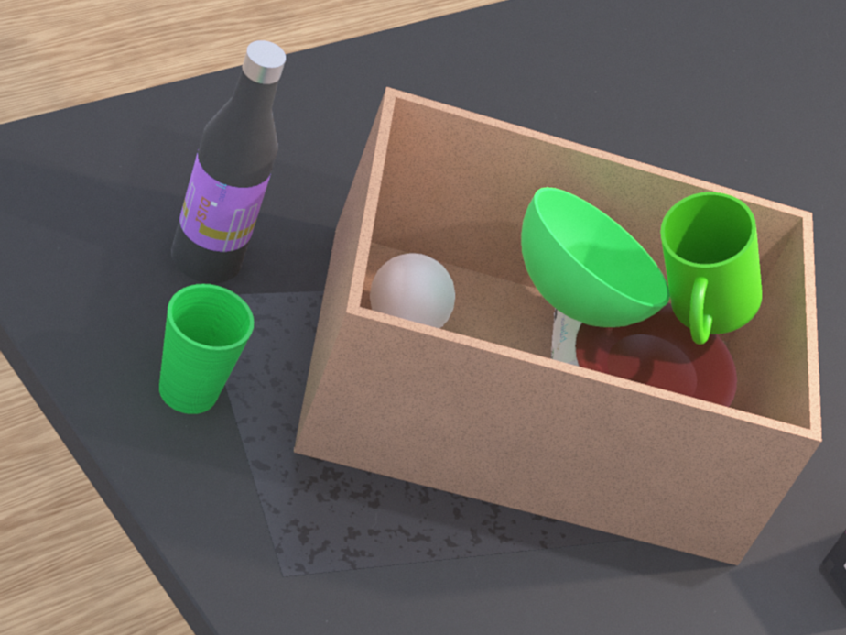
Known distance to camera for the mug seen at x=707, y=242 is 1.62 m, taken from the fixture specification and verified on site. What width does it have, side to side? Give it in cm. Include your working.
Distance ~ 162.0 cm, as given
Edge pixels: (666, 273), (758, 259)
Size in pixels = sqrt((758 - 666)**2 + (273 - 259)**2) = 93 px
Focal length ~ 2040 px
True size = distance * size in pixels / focal length = 162.0 * 93 / 2040 = 7.4 cm
